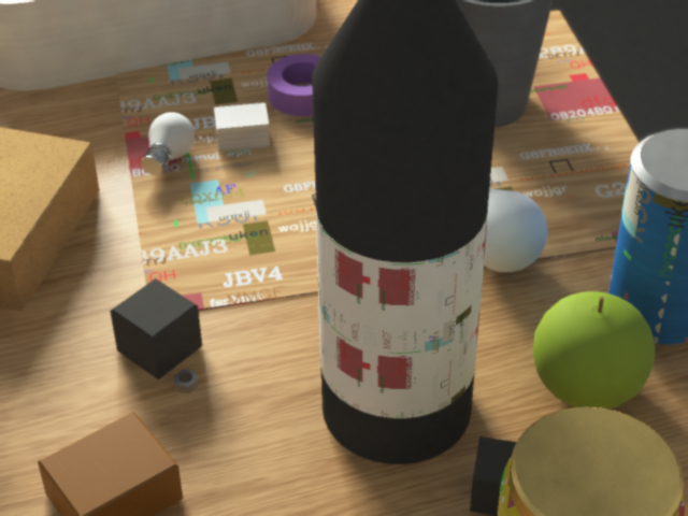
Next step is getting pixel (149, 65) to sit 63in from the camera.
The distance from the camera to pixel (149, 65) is 41.5in.
